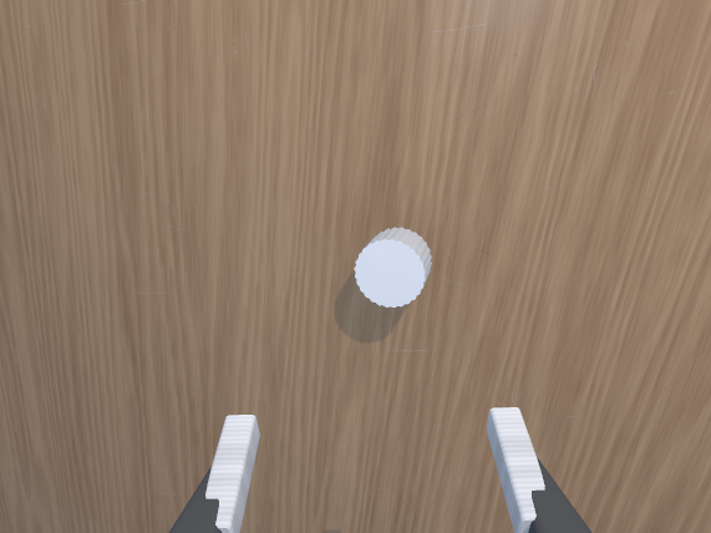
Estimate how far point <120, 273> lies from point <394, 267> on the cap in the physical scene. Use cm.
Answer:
Roughly 19.1 centimetres.
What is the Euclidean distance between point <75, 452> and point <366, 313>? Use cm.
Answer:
Roughly 28.2 centimetres.
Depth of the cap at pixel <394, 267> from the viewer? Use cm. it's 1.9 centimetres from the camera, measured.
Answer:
That 1.9 centimetres doesn't fit this picture. I'd estimate 23.6 centimetres.
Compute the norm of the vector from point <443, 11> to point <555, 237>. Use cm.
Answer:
Roughly 11.9 centimetres.
